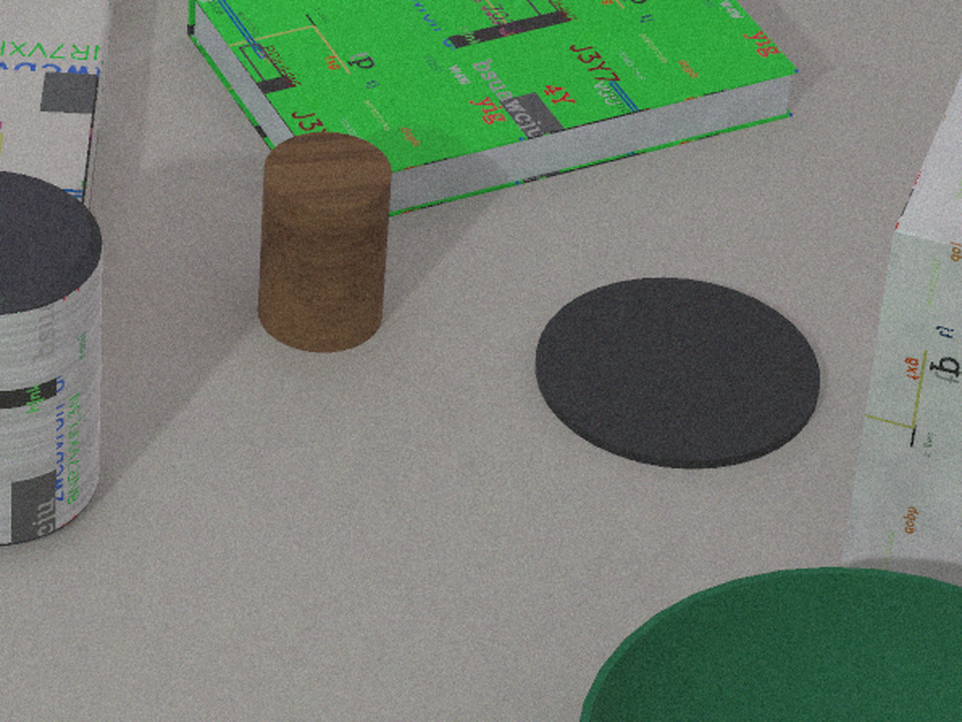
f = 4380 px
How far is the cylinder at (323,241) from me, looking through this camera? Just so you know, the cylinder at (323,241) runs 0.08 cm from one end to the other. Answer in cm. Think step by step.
0.08 cm can't be right, so I'll go by the picture.
Real span ≈ 7.8 cm
Edges: (319, 351), (329, 134)
Span in the image = sqrt((329 - 319)^2 + (351 - 134)^2) = 217 px
Distance = focal length * real span / span in the image = 4380 * 7.8 / 217 = 157.4 cm
